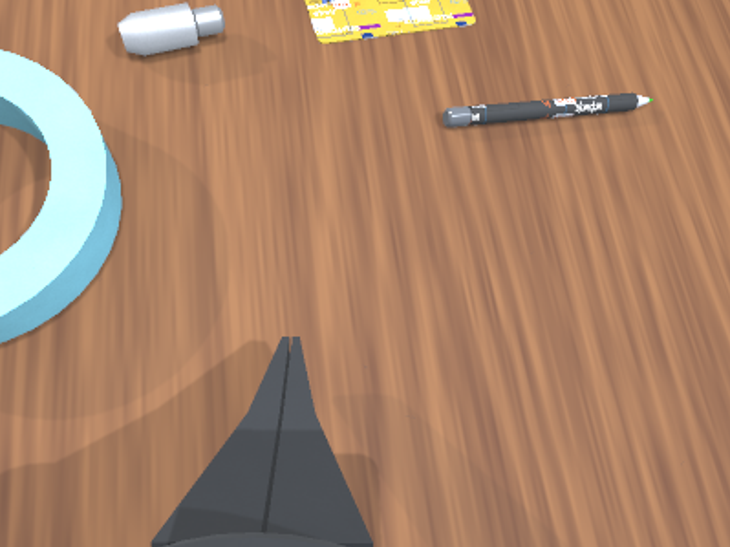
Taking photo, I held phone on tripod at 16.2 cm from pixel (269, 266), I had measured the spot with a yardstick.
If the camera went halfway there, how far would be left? 8.1 cm
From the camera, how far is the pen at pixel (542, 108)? 19.8 cm
